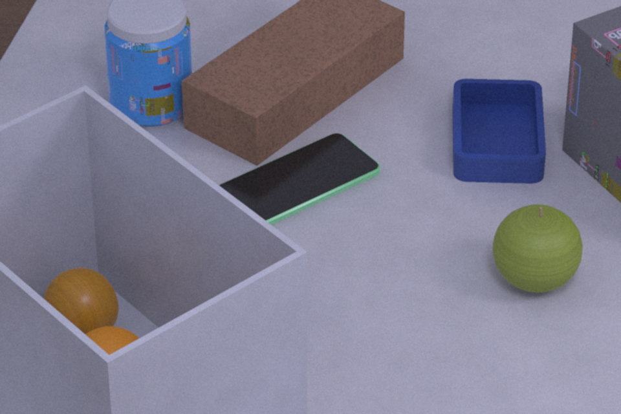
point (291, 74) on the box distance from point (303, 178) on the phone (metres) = 0.12
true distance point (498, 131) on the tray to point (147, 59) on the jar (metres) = 0.36
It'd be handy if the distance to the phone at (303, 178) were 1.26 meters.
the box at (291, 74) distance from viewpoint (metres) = 2.3
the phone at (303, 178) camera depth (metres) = 2.26
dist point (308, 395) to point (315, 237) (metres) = 0.22
